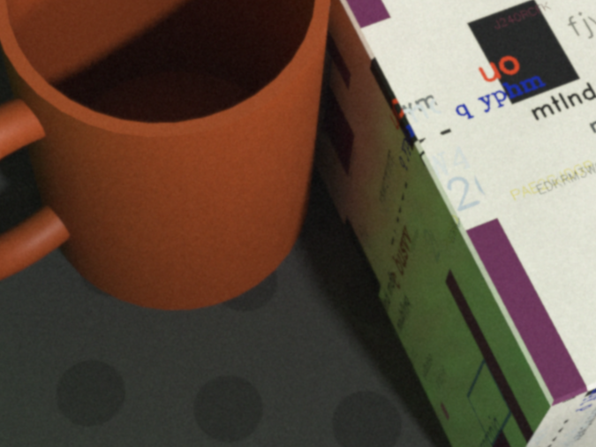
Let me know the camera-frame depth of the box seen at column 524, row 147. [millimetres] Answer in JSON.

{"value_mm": 315}

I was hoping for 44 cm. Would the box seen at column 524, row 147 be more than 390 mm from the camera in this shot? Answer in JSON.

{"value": false}

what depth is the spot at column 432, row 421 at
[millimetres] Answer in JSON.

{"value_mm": 382}

